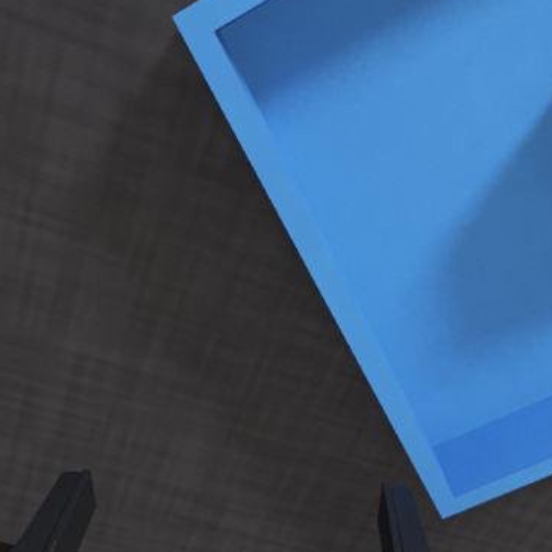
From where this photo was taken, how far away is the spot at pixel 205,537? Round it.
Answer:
About 9 inches.
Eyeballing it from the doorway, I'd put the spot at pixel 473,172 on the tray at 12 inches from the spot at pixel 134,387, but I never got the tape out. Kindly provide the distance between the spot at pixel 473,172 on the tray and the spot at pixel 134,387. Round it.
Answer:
About 5 inches.
